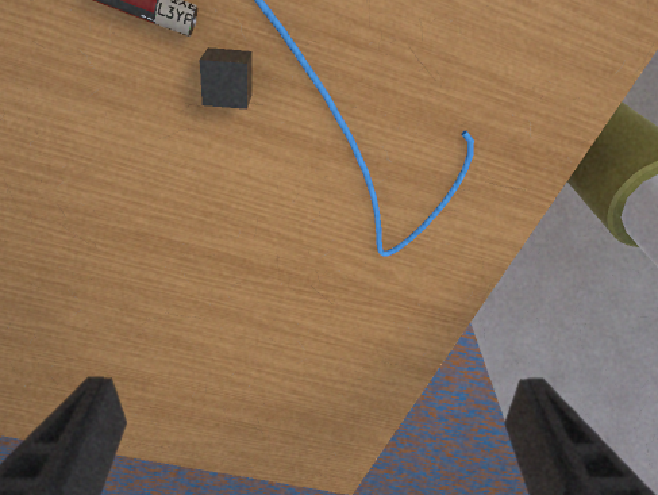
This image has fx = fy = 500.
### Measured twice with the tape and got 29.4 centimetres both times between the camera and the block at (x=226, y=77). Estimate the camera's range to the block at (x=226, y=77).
29.4 centimetres.

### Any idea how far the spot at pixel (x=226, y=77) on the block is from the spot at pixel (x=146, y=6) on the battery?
5.6 centimetres.

